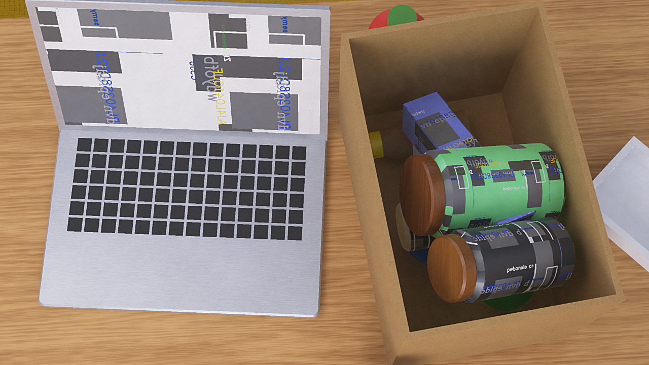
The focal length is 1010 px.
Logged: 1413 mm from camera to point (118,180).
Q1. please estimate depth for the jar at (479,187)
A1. roughly 1169 mm

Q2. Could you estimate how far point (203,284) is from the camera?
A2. roughly 1369 mm

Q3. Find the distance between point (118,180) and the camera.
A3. 1413 mm

